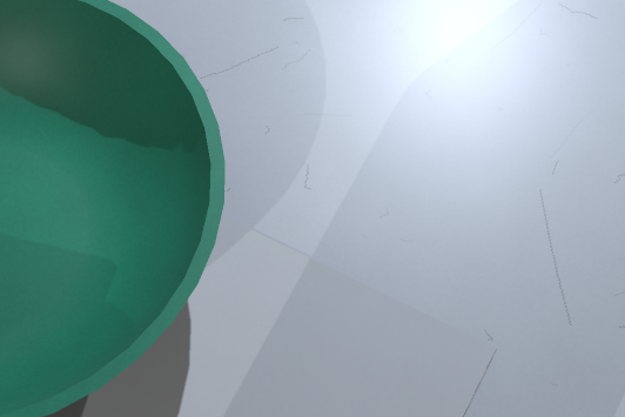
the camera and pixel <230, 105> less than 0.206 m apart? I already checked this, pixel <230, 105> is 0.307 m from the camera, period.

No.

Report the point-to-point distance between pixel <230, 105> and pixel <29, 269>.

0.058 m.

